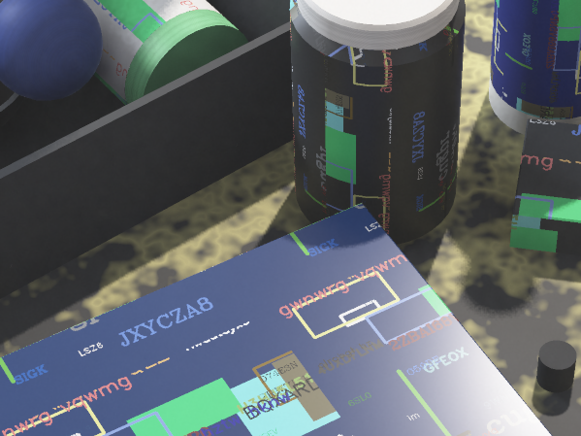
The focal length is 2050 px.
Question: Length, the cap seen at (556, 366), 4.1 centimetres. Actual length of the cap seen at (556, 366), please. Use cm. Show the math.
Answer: True size = 4.1 cm (as stated)
There's nothing to calculate: the length is 4.1 cm.
